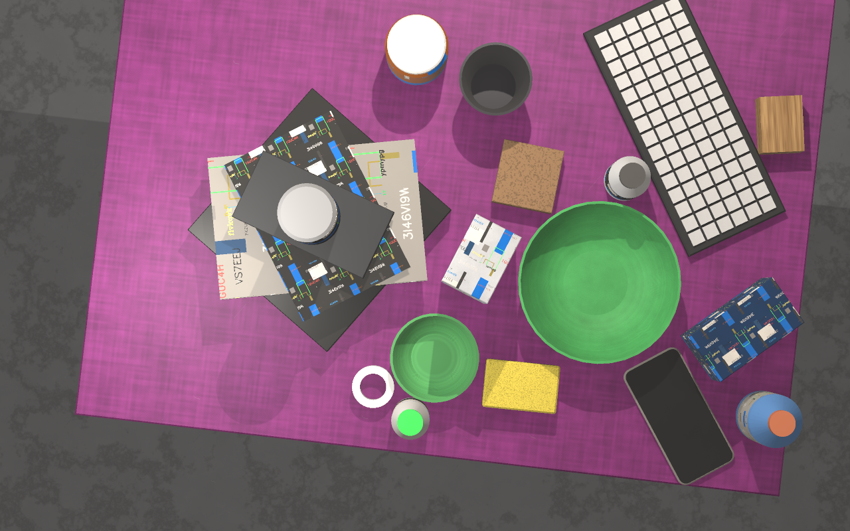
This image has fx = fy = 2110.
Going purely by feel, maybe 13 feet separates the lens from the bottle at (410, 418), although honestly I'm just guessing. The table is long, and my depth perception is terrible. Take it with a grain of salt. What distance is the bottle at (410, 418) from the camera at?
It's roughly 8 feet from the lens.
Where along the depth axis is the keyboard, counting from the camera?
About 8.4 feet.
